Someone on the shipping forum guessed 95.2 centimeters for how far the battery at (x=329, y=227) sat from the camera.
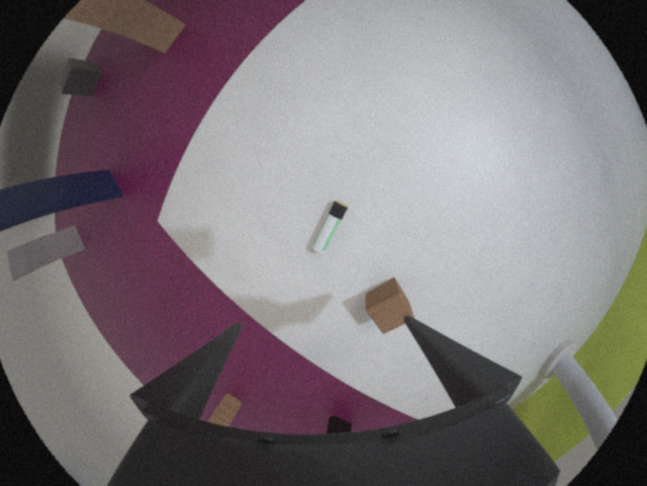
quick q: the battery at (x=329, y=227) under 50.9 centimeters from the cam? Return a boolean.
True
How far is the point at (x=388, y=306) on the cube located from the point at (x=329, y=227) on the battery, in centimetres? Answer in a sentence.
The distance from the point at (x=388, y=306) on the cube to the point at (x=329, y=227) on the battery is 8.9 centimeters.
